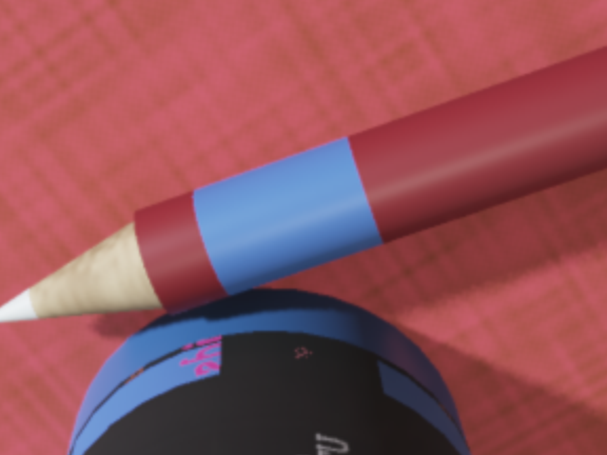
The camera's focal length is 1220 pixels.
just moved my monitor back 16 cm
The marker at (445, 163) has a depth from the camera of 16.6 cm.
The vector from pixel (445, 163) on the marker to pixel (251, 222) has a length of 2.8 cm.
